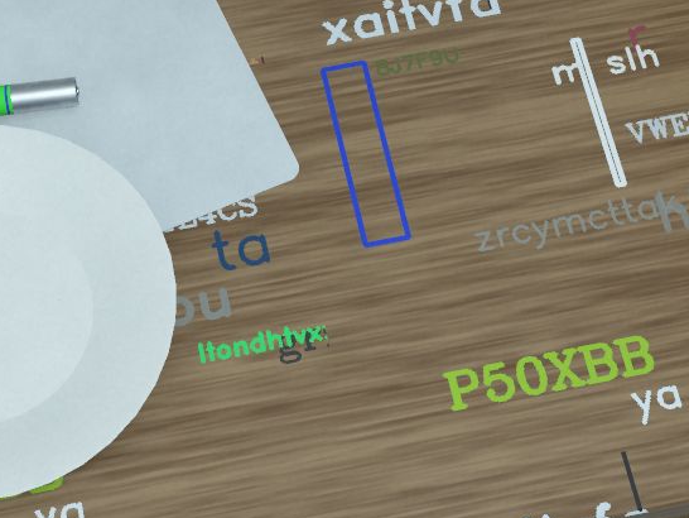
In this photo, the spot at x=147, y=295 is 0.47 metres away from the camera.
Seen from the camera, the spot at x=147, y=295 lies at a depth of 0.47 metres.
